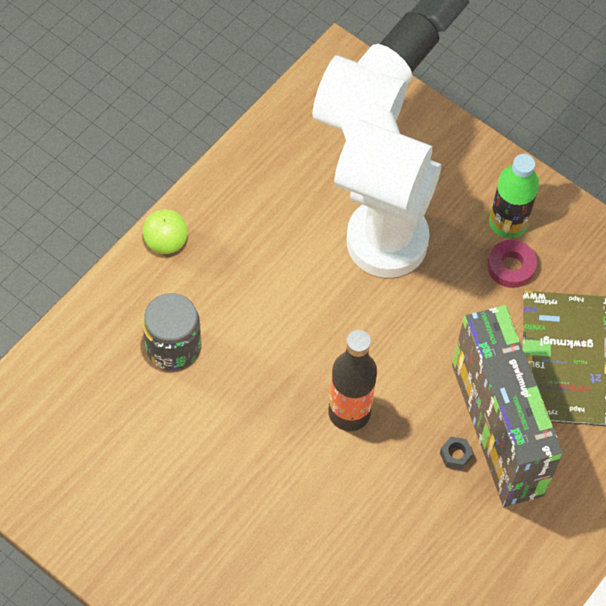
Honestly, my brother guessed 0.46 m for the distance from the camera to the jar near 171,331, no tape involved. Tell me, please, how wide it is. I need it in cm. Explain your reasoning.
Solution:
Distance: about 232.7 cm
Endpoints: (144, 335), (200, 328)
Span in pixels = sqrt((200 - 144)^2 + (335 - 328)^2) = 56 px
Focal length: about 1700 px
Actual span = distance * span in pixels / focal length = 232.7 * 56 / 1700 = 7.7 cm
